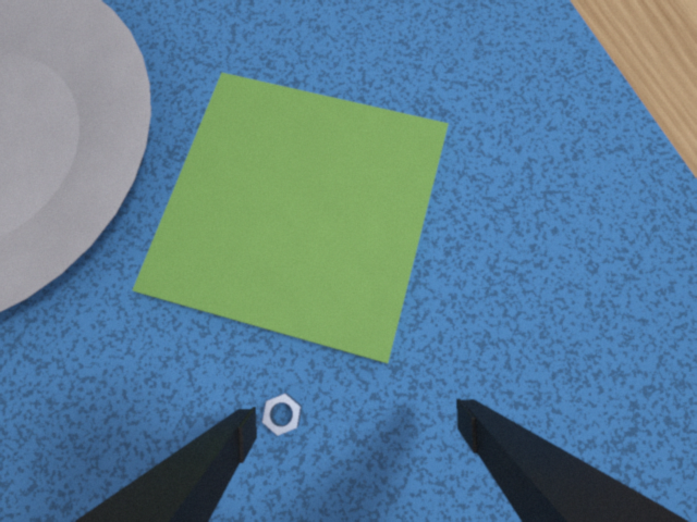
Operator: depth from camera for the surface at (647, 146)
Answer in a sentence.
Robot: The surface at (647, 146) sits about 194 millimeters away.
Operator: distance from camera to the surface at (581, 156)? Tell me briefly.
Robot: Around 194 millimeters.
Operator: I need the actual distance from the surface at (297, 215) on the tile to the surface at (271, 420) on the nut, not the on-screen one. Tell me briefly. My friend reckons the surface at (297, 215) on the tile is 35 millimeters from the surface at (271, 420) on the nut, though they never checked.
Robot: 81 millimeters
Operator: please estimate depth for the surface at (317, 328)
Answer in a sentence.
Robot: Its depth is about 173 millimeters.
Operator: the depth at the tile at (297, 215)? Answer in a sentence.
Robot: The tile at (297, 215) sits about 186 millimeters away.
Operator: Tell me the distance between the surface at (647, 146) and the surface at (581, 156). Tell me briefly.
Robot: Approximately 30 millimeters.
